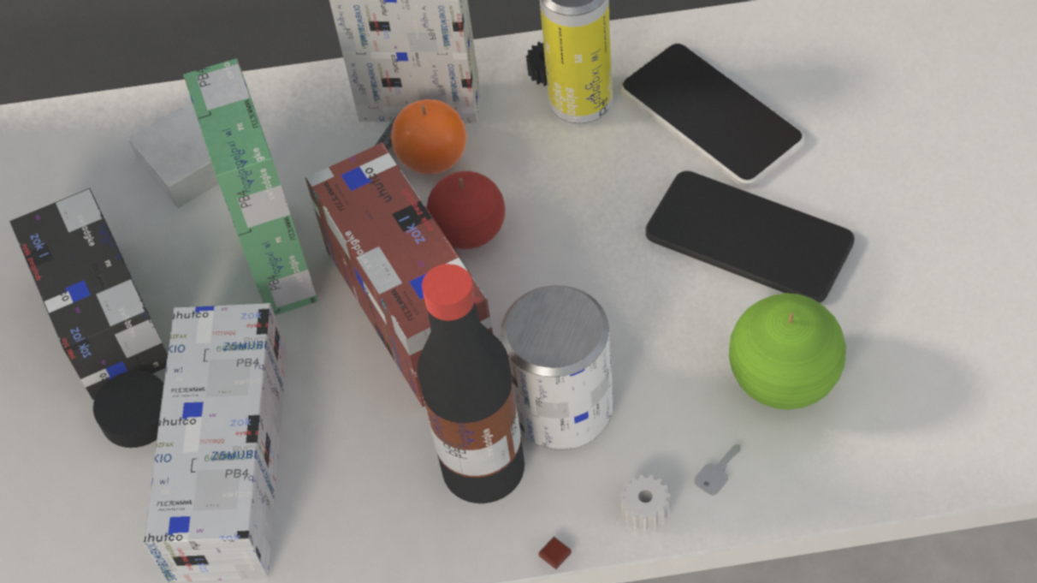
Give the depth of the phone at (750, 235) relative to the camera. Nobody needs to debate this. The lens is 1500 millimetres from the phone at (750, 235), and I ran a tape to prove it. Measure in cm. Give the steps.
Depth ≈ 150.0 cm (given)
There's nothing to calculate: the depth is 150.0 cm.
